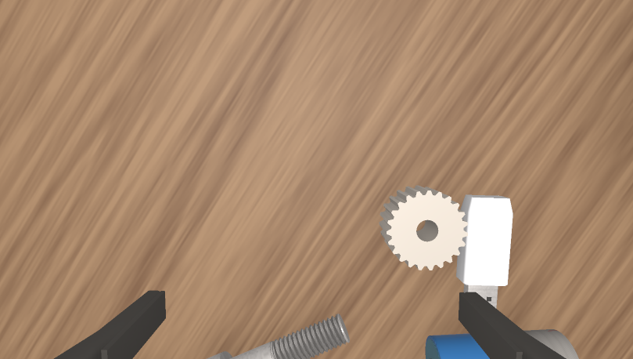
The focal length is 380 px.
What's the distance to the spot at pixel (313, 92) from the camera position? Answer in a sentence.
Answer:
I'd estimate 15.3 cm.
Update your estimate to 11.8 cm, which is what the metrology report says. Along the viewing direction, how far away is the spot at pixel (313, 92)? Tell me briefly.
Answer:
11.8 cm from the camera.
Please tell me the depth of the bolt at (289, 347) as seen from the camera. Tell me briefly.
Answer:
Depth: 11.5 cm.
